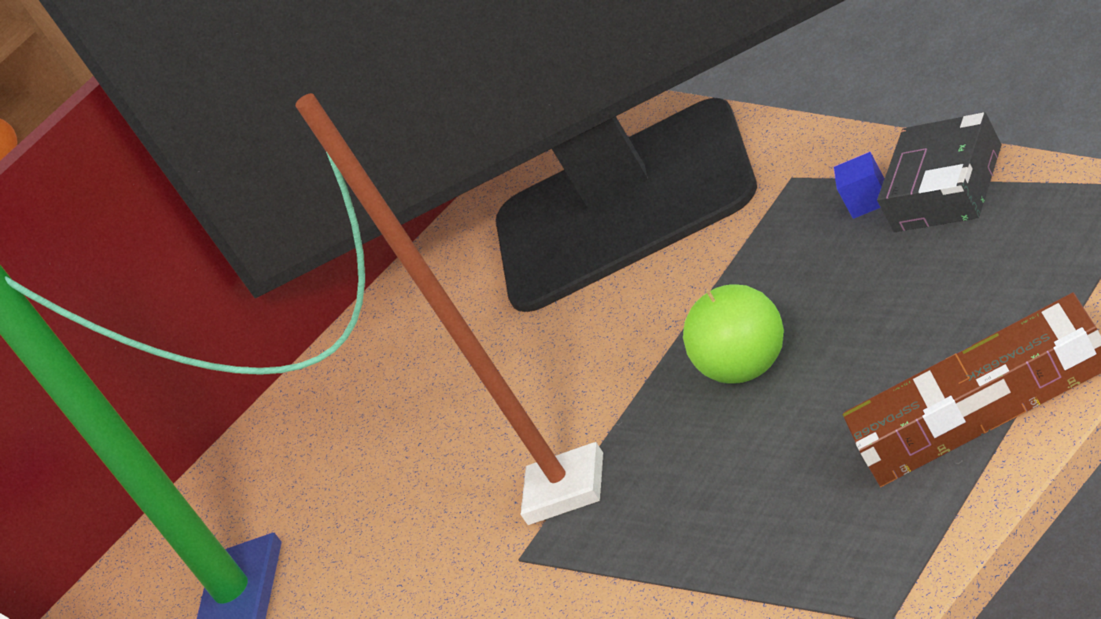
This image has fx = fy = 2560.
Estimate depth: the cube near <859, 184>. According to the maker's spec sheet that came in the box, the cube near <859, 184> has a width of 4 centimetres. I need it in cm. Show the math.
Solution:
Real size = 4.0 cm (given)
Edges: (840, 194), (883, 176)
Size in pixels = √((883 - 840)² + (194 - 176)²) = 47 px
Distance from the camera = focal length × real size / size in pixels = 2560 × 4.0 / 47 = 217.9 cm
